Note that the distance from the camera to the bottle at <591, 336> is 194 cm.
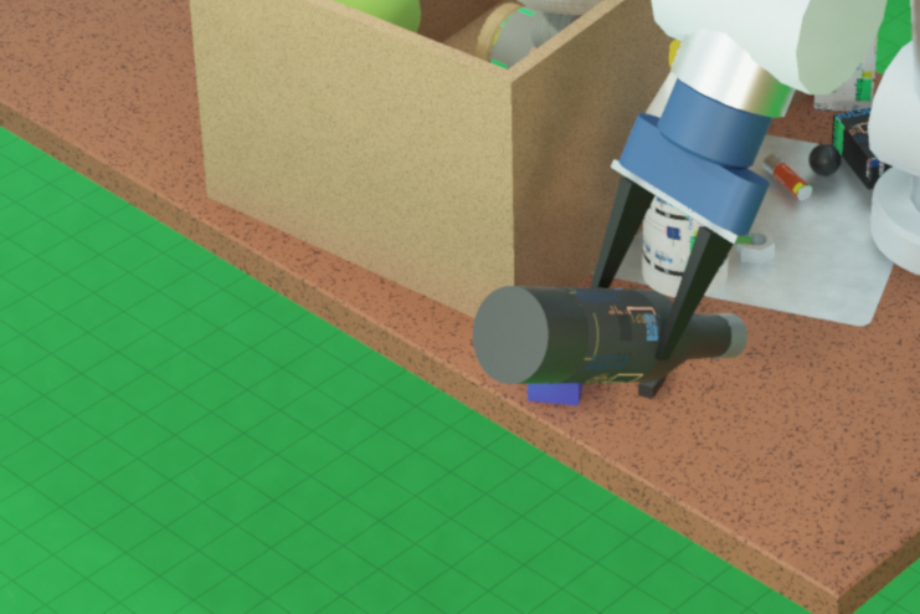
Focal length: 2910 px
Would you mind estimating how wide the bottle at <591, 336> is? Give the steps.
Depth ≈ 194.0 cm (given)
Edge pixels: (610, 288), (610, 382)
Size in the image = 382 − 288 = 94 px
True size = depth × size in the image ÷ focal length = 194.0 × 94 ÷ 2910 = 6.3 cm
